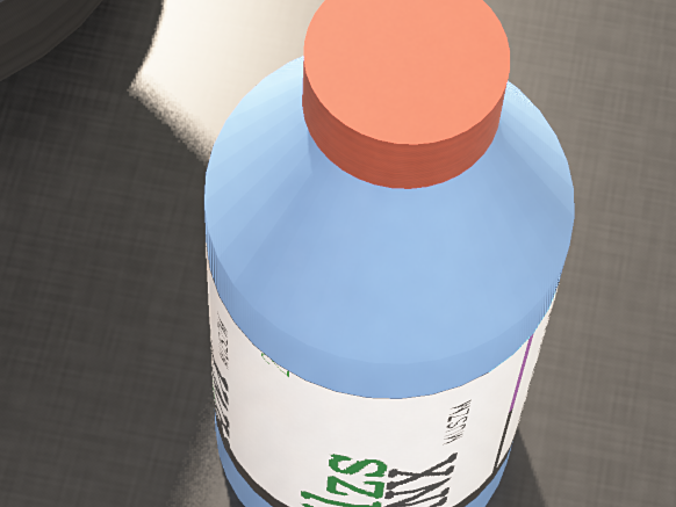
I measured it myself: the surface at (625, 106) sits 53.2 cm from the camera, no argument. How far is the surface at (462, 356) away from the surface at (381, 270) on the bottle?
2.6 cm.
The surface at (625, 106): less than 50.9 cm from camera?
No.
